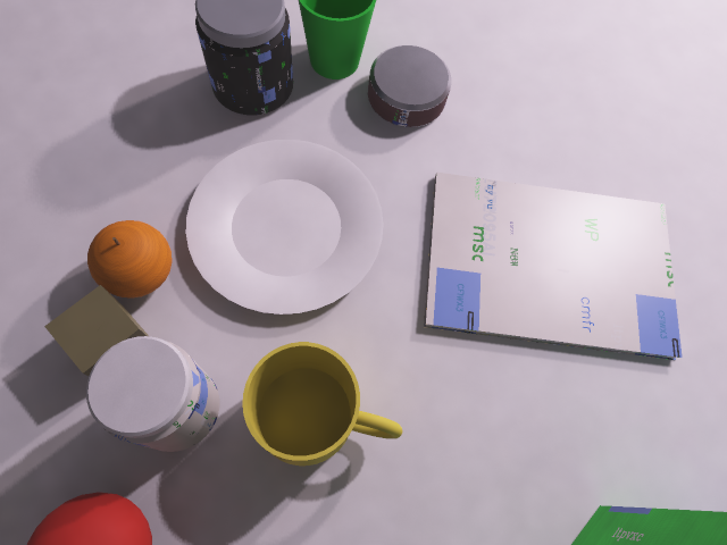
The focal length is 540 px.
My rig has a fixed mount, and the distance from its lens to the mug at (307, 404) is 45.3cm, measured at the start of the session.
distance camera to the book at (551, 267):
51.1cm.
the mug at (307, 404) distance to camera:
45.3cm.
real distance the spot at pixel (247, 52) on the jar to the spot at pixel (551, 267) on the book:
34cm.
